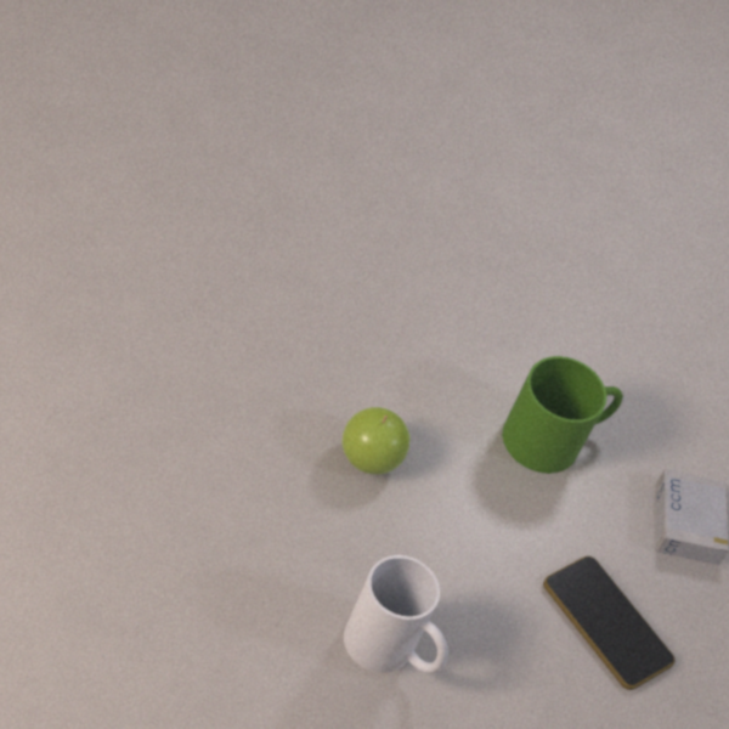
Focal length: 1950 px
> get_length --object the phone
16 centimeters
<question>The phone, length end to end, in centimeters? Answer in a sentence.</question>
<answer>The answer is 16 centimeters.</answer>
